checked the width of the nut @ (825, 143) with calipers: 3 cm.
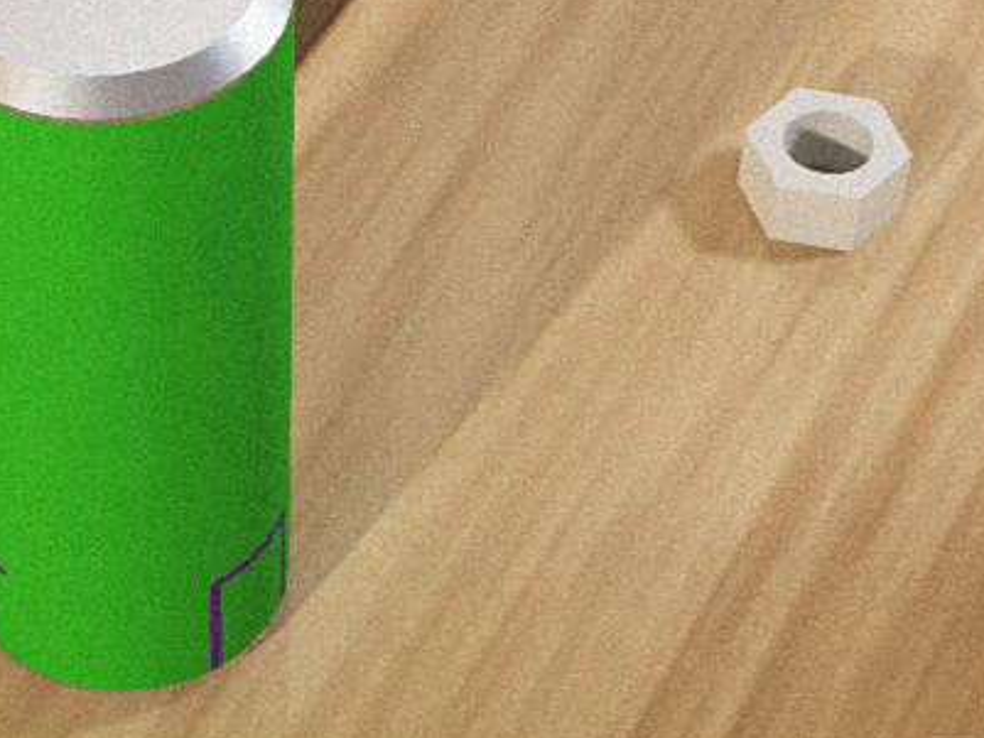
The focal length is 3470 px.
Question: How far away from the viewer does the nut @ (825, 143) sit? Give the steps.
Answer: True span ≈ 3.0 cm (from the question)
Opposite edges: (741, 155), (903, 182)
Apparent span = √((903 - 741)² + (182 - 155)²) = 164 px
Depth = focal length · true span / apparent span = 3470 · 3.0 / 164 = 63.5 cm
